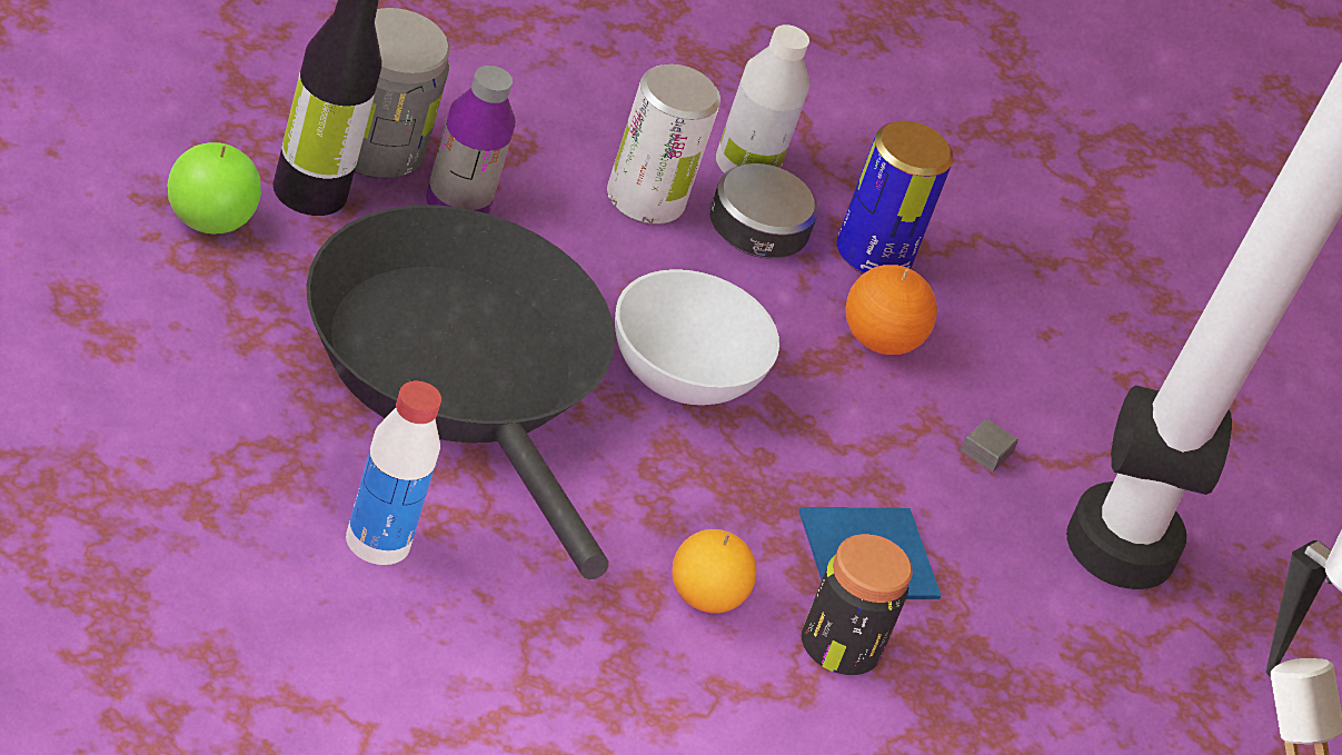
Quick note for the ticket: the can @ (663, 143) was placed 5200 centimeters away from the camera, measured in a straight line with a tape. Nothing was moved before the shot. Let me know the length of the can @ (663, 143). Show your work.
5200 centimeters can't be right, so I'll go by the picture.
Distance from the camera: about 321.0 cm
Opposite edges: (637, 220), (688, 67)
Apparent size = sqrt((688 - 637)^2 + (220 - 67)^2) = 161 px
Focal length: about 3990 px
Physical size = distance from the camera * apparent size / focal length = 321.0 * 161 / 3990 = 13.0 cm
